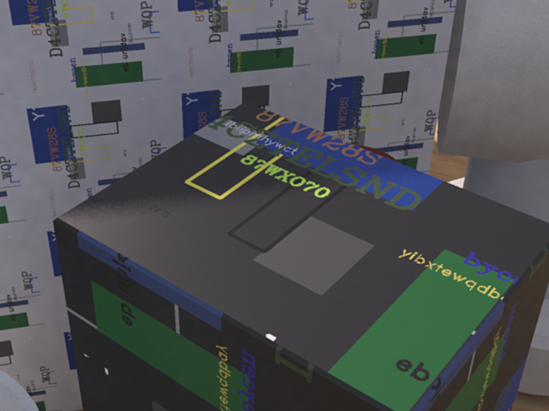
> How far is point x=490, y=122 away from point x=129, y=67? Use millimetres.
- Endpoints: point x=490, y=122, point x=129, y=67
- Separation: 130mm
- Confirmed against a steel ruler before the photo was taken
130mm
